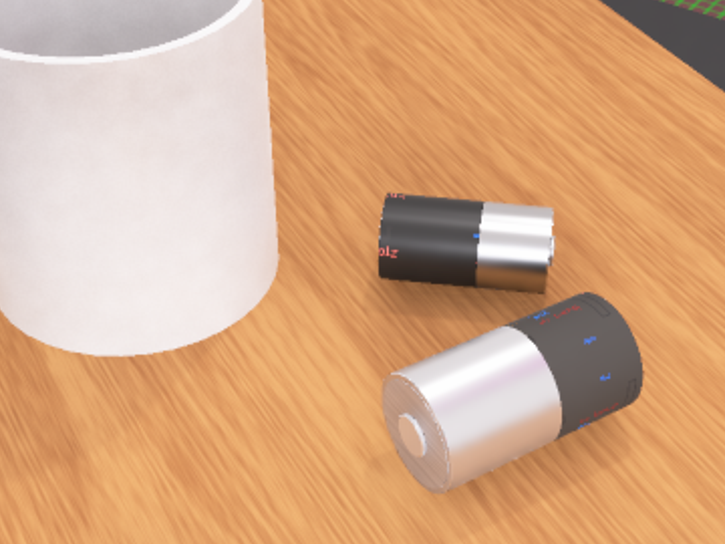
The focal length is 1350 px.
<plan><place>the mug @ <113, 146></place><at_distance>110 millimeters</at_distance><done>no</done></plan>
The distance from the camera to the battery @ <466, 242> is 393 millimeters.
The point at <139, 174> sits 351 millimeters from the camera.
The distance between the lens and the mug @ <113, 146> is 344 millimeters.
